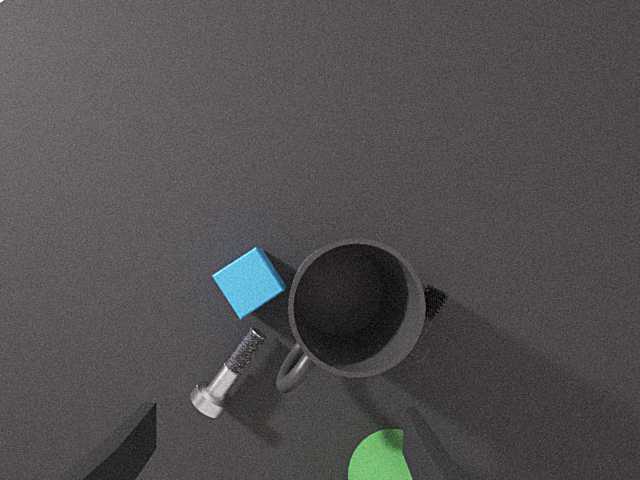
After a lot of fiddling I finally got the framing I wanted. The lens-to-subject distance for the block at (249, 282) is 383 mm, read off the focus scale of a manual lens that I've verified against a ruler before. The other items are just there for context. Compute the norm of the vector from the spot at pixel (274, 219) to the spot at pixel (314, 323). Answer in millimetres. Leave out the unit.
131
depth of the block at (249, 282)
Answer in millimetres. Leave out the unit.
383
